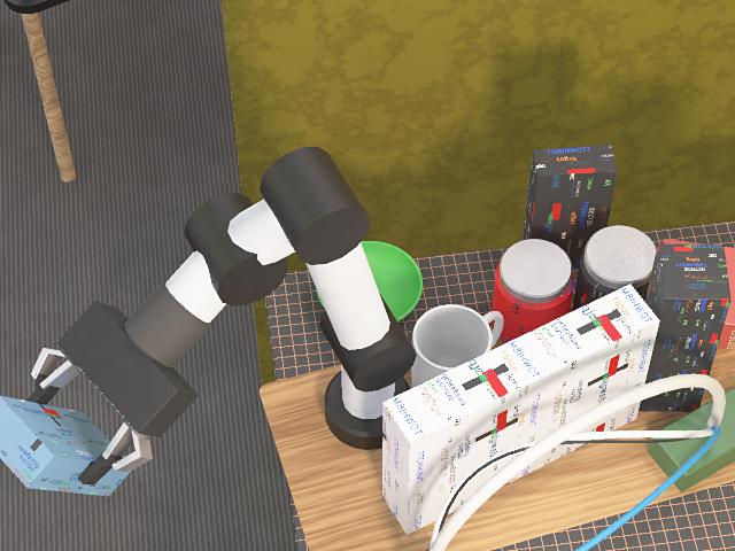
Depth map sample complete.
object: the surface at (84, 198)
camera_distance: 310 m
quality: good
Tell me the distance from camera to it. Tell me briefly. 310 m can't be right. It looks like about 306 centimeters.
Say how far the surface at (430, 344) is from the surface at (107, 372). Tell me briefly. 43 centimeters
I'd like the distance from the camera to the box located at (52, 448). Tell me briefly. Estimated at 155 centimeters.
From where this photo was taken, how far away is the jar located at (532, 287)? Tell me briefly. Around 184 centimeters.
